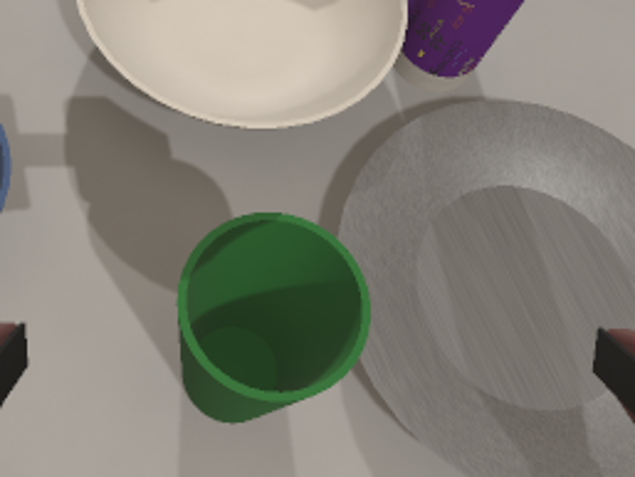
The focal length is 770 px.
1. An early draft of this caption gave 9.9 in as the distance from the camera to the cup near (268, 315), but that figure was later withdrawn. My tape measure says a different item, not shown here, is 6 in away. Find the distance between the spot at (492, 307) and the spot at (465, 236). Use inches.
1.5
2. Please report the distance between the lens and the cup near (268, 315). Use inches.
13.4
